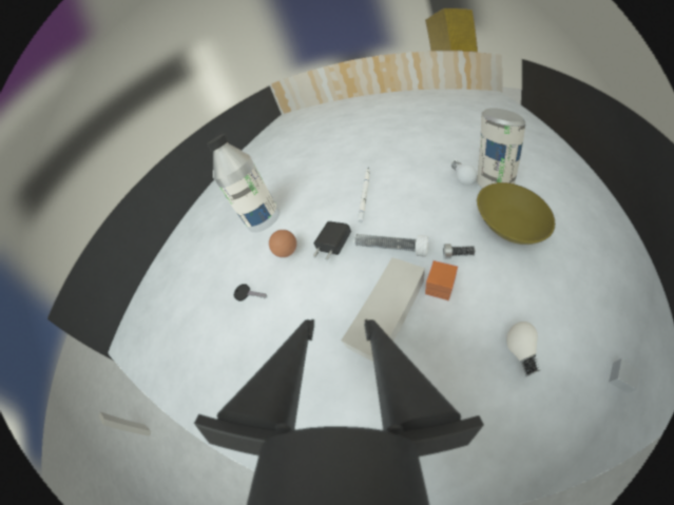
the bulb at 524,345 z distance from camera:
14.1 centimetres
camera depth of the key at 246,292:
29.6 centimetres
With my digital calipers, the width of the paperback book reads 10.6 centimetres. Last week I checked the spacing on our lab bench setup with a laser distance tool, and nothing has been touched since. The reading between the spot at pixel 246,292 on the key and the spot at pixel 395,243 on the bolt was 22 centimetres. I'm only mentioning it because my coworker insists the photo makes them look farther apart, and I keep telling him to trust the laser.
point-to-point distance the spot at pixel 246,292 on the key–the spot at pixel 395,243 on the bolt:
22 centimetres
